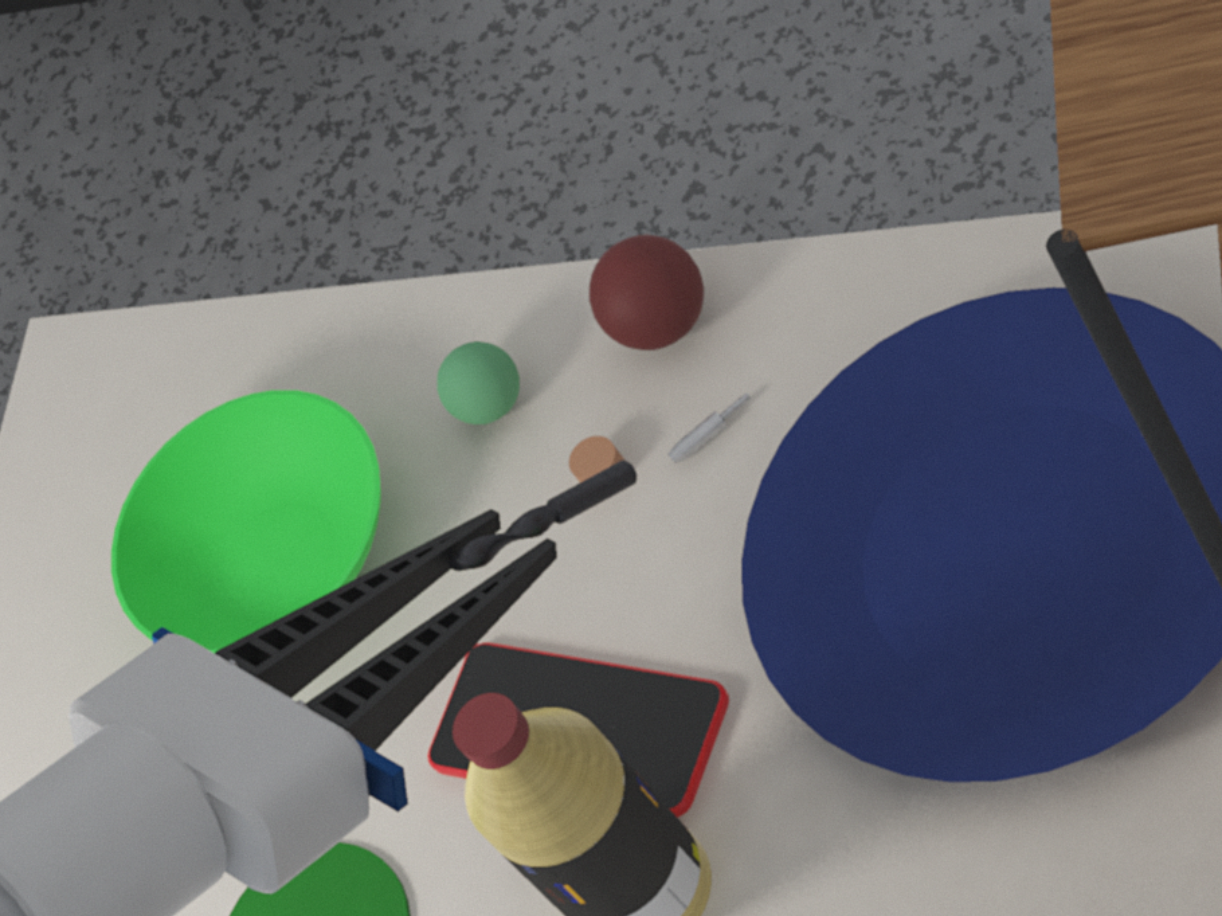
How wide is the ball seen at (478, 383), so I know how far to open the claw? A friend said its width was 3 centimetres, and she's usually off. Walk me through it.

Distance ≈ 171.4 cm
Opposite edges: (437, 382), (519, 382)
Apparent span = 519 - 437 = 82 px
Focal length ≈ 3360 px
True span = distance × apparent span / focal length = 171.4 × 82 / 3360 = 4.2 cm
